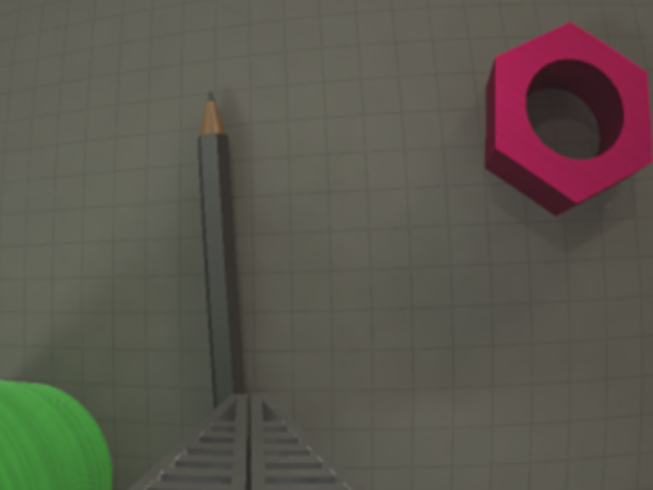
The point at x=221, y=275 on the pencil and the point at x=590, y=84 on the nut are 10.5 cm apart.
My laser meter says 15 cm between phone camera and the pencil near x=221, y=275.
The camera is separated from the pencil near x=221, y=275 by 15 cm.
